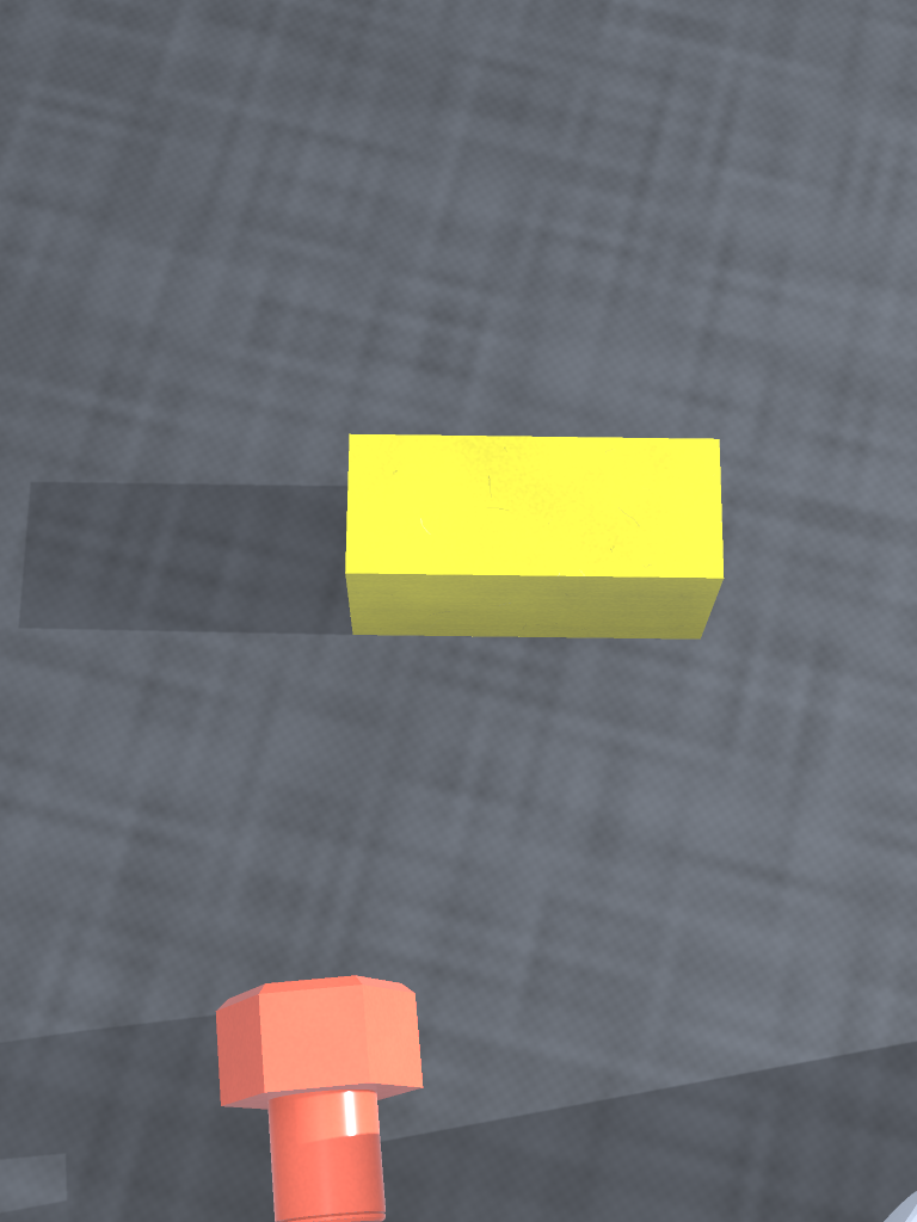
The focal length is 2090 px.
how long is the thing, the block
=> 6.9 centimetres
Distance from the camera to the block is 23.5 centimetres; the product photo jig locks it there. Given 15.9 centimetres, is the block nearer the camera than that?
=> no
